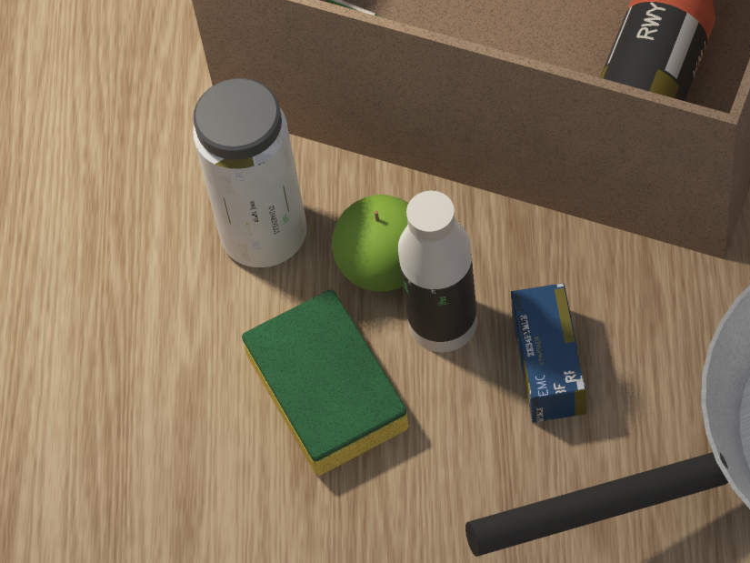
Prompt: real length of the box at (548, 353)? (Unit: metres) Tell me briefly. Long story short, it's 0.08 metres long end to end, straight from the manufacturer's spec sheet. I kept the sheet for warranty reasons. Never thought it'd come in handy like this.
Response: 0.08 metres end to end.

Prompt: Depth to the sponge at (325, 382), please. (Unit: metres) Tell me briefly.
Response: That's 1.42 metres.

